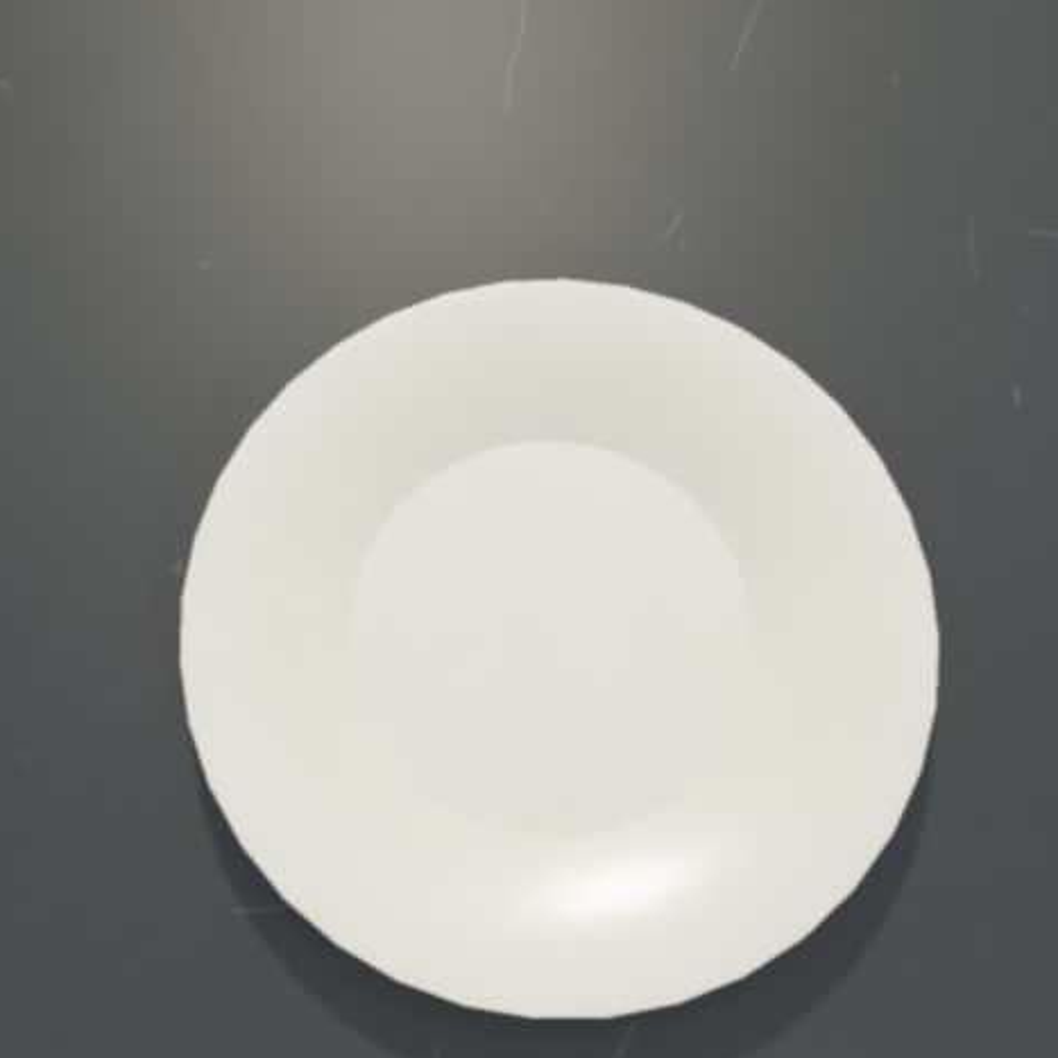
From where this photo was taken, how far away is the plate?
0.27 metres
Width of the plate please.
0.149 metres
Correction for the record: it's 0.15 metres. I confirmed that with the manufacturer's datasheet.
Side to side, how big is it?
0.15 metres
